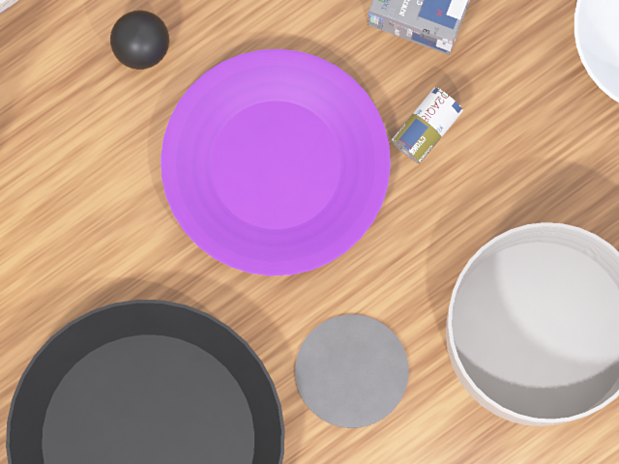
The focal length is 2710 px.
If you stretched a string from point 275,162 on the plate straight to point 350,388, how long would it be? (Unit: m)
Around 0.21 metres, point to point.

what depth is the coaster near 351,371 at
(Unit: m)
2.38 metres.

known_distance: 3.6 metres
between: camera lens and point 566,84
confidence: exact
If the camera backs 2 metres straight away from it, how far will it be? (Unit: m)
Going by the figure you gave, it's 5.6 metres.

